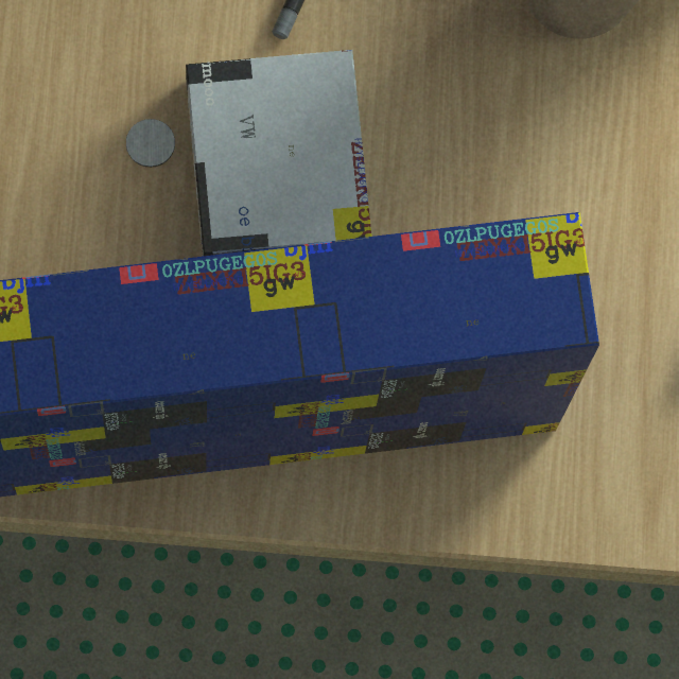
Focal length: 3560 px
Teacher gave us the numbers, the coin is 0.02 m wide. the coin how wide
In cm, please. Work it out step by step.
Real span ≈ 2.0 cm (as stated)
Answer: 2.0 cm
